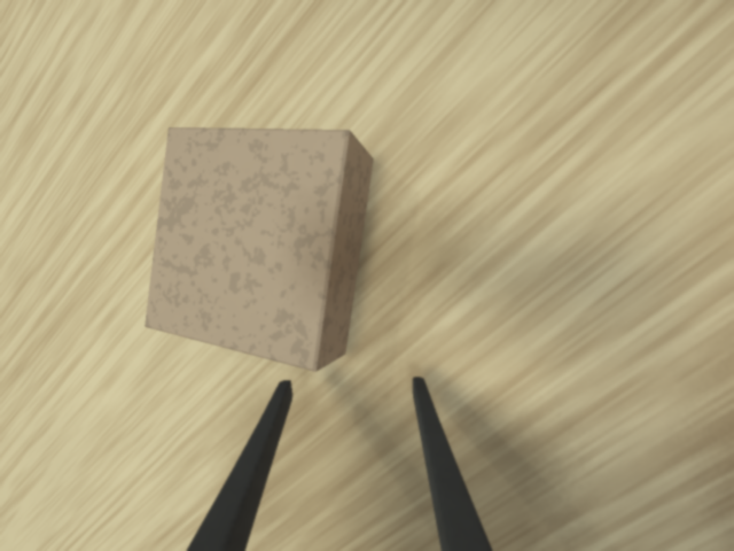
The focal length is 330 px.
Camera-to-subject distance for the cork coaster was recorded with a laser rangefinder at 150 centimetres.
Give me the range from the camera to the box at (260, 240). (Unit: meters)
In camera coordinates, the box at (260, 240) has a depth of 0.098 meters.

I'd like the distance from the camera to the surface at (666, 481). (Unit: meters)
The distance between the lens and the surface at (666, 481) is 0.088 meters.

